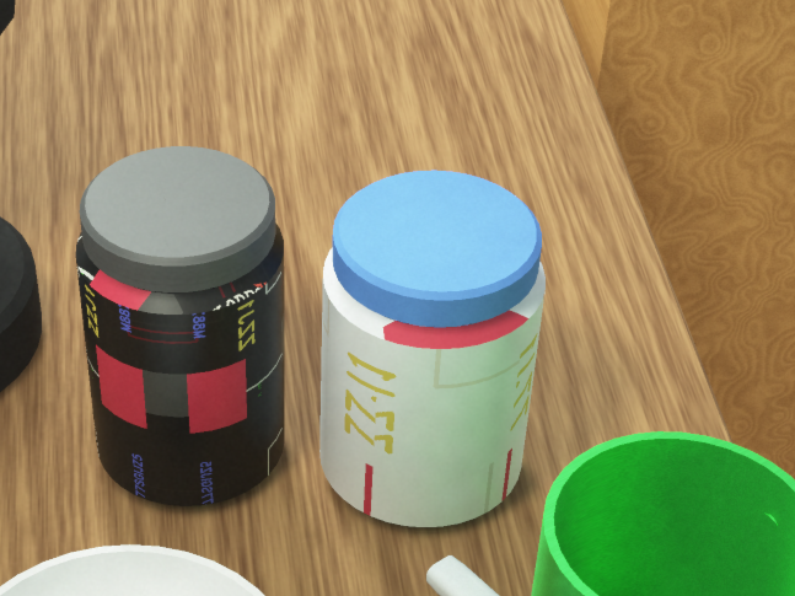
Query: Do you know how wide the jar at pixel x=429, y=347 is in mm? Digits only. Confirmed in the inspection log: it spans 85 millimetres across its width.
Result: 85
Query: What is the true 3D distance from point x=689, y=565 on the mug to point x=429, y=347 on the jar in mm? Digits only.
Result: 128
